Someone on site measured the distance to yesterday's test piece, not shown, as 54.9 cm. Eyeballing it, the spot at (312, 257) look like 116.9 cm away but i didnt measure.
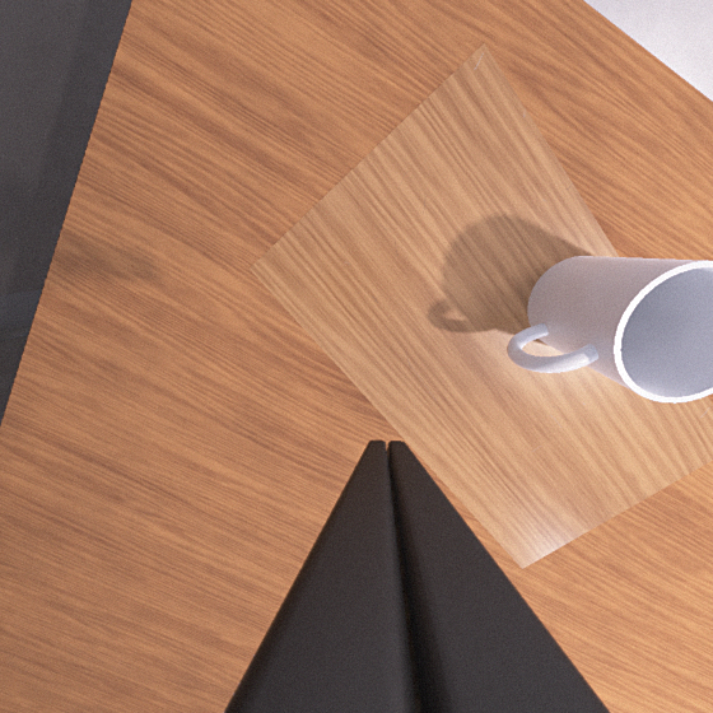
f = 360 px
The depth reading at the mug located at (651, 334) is 24.8 cm.
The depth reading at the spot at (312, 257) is 28 cm.
